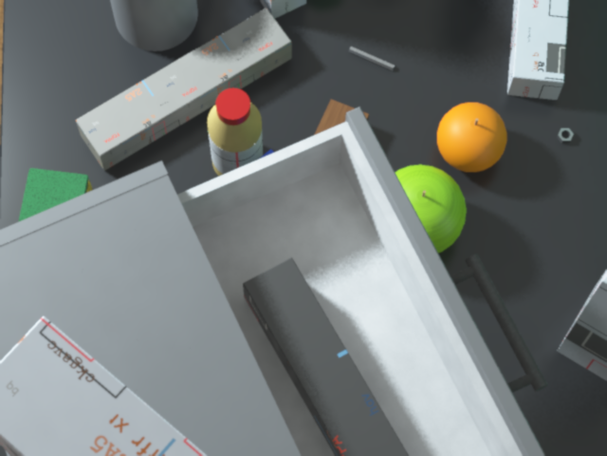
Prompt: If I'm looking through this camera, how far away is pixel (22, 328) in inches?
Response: Maybe 41.5 inches.

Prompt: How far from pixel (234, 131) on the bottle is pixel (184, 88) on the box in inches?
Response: About 4.4 inches apart.

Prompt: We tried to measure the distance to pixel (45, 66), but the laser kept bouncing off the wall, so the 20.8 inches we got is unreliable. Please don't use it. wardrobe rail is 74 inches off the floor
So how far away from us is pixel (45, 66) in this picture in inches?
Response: The camera is 56.3 inches from pixel (45, 66).

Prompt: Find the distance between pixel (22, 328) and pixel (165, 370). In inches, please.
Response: They're about 4.3 inches apart.

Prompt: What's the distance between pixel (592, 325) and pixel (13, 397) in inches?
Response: That's roughly 24.8 inches.

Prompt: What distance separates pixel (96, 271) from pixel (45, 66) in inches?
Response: The distance is about 16.5 inches.

